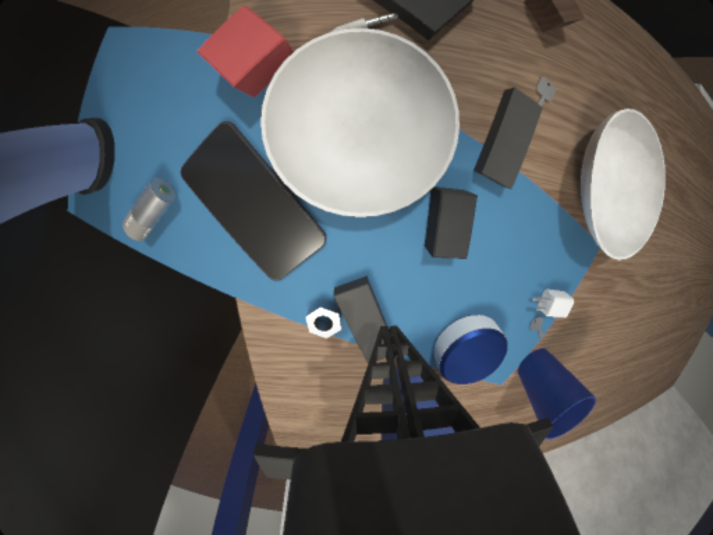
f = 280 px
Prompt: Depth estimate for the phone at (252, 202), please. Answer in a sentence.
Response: It's roughly 0.227 metres from the lens.

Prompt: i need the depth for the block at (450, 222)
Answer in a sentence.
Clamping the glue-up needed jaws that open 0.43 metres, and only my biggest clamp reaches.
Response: It's roughly 0.214 metres from the lens.

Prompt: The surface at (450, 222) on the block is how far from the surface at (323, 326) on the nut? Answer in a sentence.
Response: I get 0.163 metres.

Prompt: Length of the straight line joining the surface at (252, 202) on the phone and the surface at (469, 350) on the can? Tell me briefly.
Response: roughly 0.261 metres

